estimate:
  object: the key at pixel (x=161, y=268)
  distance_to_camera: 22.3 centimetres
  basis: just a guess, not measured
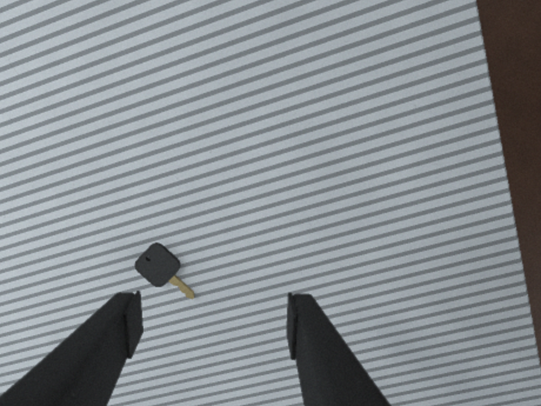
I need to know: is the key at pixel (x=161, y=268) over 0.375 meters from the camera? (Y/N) N
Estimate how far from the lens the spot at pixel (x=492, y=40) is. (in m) 0.917
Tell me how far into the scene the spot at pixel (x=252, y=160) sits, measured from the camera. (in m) 0.232
